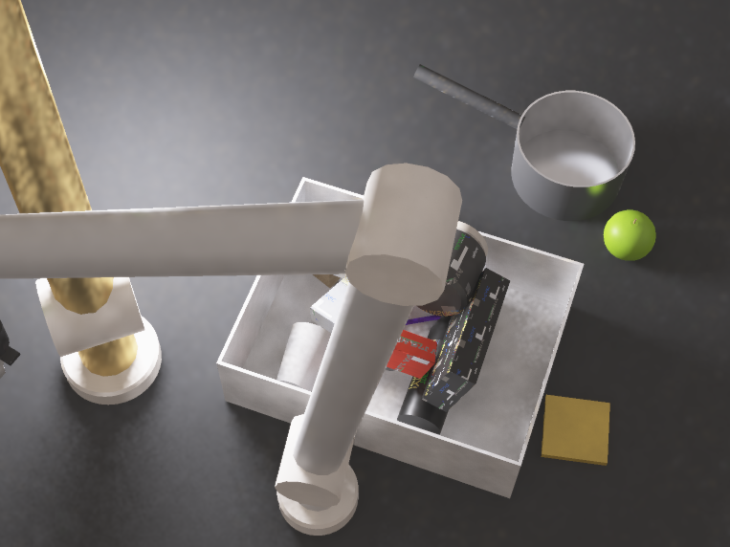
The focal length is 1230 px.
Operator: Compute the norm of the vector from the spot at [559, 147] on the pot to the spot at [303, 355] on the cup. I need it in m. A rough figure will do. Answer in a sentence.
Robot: Measured in 3D, the distance from the spot at [559, 147] on the pot to the spot at [303, 355] on the cup is 0.5 m.
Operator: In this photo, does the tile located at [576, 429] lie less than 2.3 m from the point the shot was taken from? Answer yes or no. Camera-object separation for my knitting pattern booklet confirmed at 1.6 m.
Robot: Yes.
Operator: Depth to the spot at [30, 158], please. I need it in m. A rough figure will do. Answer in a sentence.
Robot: The camera is separated from the spot at [30, 158] by 1.3 m.
